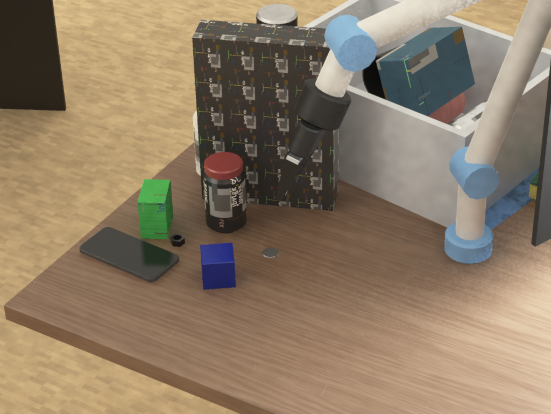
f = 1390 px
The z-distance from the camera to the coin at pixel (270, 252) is 7 ft.
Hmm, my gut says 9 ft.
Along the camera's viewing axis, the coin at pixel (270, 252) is 7 ft out.
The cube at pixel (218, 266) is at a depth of 6 ft.
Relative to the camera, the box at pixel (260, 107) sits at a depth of 7 ft.
